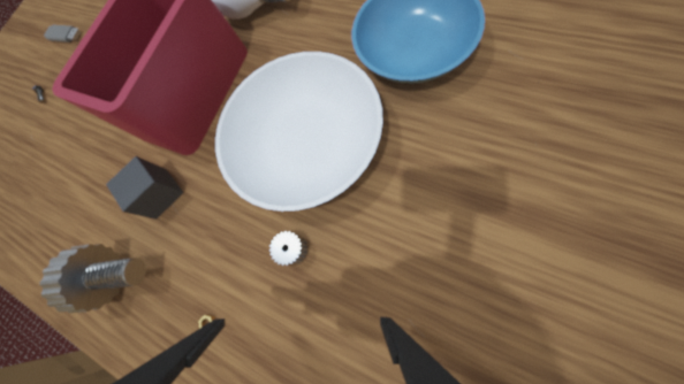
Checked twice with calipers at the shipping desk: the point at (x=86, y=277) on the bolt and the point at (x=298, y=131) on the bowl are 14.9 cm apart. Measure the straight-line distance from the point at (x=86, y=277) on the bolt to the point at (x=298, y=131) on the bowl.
14.9 cm
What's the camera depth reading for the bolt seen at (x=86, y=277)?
That's 17.1 cm.
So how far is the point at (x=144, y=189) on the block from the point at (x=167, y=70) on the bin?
Straight line: 7.2 cm.
